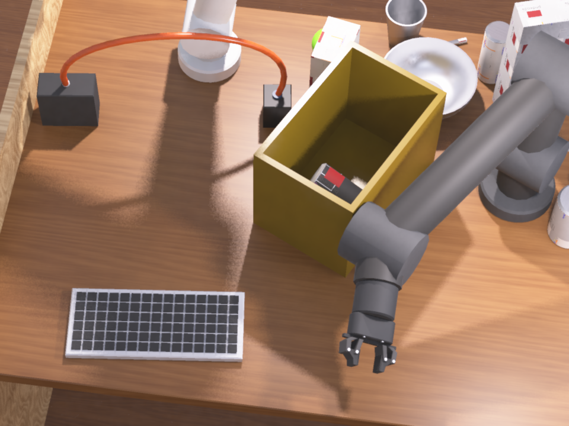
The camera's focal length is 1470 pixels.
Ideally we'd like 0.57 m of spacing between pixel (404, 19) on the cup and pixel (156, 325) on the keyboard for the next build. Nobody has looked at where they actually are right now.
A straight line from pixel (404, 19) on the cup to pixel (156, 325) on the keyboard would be 0.81 m long.
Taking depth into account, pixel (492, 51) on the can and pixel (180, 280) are 0.73 m apart.
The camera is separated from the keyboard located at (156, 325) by 2.53 m.
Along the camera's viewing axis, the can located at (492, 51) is 2.76 m out.
